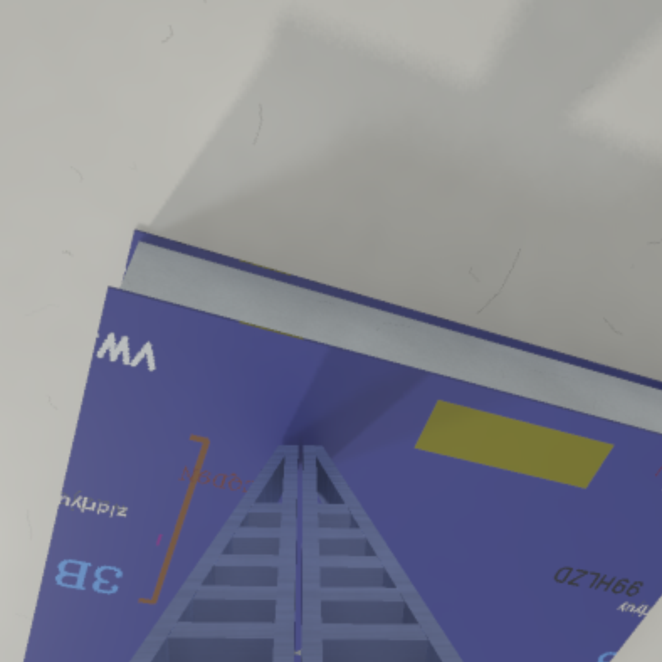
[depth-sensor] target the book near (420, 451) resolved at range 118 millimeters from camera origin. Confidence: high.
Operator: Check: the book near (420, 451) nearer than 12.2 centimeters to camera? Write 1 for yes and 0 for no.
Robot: 1
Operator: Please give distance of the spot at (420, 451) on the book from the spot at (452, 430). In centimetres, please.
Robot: About 0.7 centimeters.
